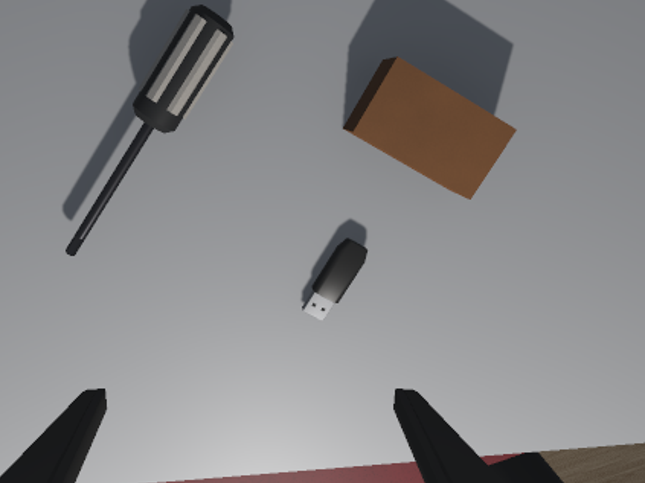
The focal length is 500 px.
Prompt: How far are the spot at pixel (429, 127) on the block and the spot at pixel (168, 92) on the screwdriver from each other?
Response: about 11.2cm

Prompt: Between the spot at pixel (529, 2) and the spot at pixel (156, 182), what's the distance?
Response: about 18.9cm

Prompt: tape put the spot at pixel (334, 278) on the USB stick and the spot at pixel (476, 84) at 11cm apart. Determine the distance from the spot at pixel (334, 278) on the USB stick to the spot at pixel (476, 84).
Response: 11cm

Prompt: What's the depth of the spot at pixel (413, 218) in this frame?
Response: about 25.2cm

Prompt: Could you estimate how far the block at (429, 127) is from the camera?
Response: about 21.8cm

